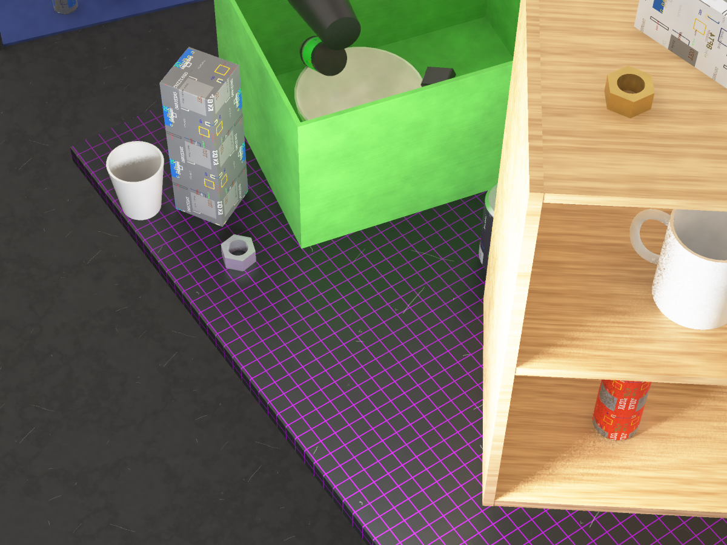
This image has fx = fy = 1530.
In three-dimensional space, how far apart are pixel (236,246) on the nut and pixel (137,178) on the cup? 0.16 metres.
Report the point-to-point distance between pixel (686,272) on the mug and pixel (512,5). 0.72 metres.
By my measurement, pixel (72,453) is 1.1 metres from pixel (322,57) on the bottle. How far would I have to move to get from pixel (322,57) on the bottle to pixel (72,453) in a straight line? 1.1 metres.
